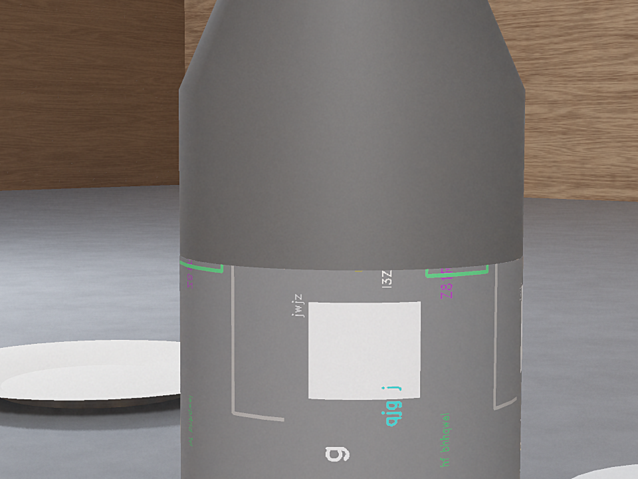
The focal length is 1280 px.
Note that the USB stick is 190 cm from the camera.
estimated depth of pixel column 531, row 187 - 383 cm
